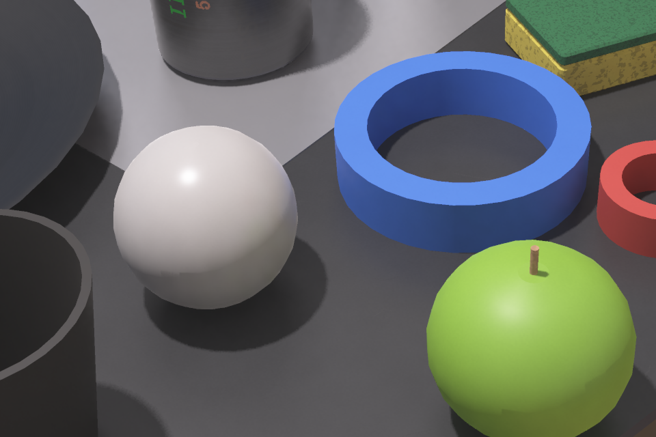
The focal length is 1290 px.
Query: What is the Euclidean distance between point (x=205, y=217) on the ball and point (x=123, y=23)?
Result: ~22.9 cm
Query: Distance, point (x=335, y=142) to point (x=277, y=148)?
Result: ~4.3 cm
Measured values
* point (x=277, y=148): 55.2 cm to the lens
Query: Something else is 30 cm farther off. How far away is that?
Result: 85.2 cm
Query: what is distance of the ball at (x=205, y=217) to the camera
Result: ~43.7 cm
